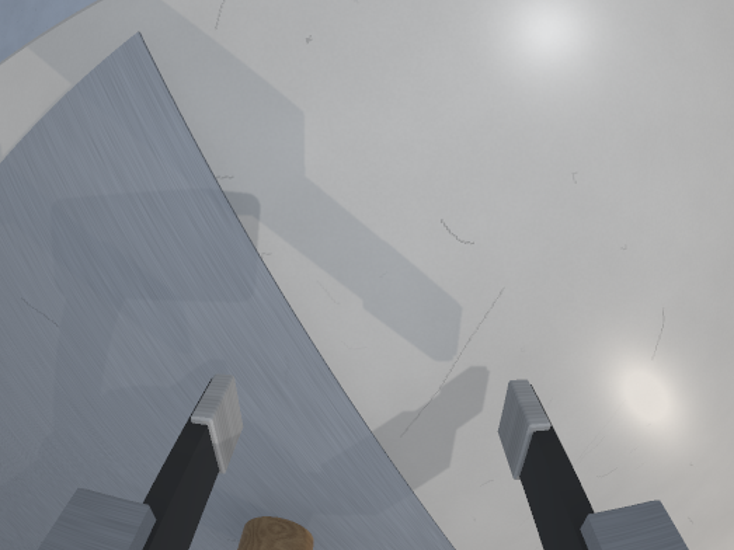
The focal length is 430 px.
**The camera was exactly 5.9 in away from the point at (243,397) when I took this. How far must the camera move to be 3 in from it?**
2.9 in.

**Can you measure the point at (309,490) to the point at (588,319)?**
Around 5.1 in.

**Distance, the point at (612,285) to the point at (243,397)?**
Around 5.4 in.

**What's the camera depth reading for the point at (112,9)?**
Around 4 in.

